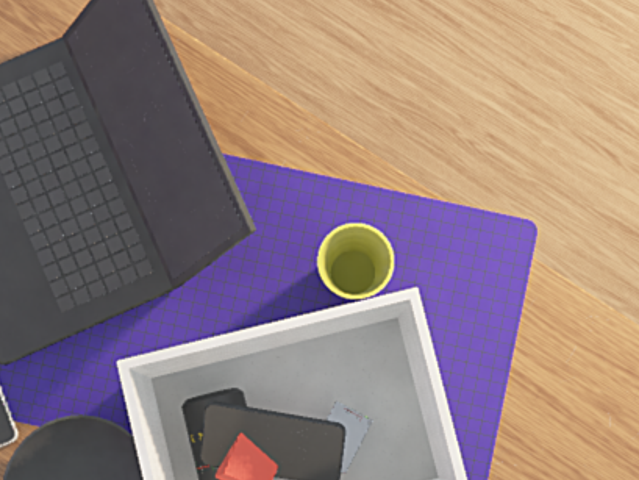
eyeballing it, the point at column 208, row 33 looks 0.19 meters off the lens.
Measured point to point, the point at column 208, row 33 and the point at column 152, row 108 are 0.86 meters apart.
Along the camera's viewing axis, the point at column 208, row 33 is 2.46 meters out.
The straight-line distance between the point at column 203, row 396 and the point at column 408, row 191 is 0.33 meters.
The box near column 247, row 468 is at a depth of 1.59 meters.
